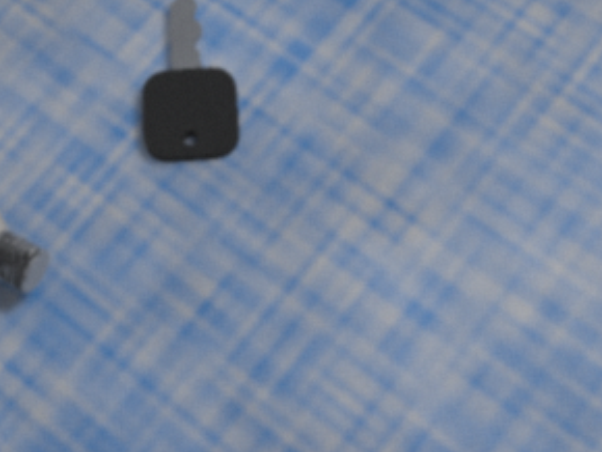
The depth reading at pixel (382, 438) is 251 millimetres.
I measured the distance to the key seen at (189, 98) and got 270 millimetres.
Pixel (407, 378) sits 251 millimetres from the camera.
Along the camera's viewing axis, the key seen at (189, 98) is 270 millimetres out.
